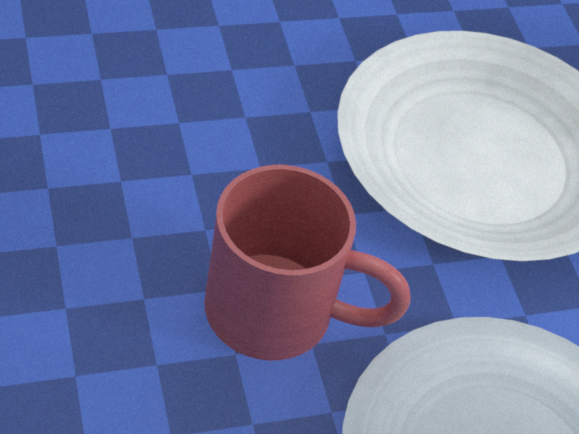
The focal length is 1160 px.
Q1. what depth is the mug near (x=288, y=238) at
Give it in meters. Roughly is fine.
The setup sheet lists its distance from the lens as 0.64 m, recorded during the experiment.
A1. It's 0.64 m.

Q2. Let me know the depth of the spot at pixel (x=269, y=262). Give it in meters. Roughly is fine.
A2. 0.65 m from the camera.

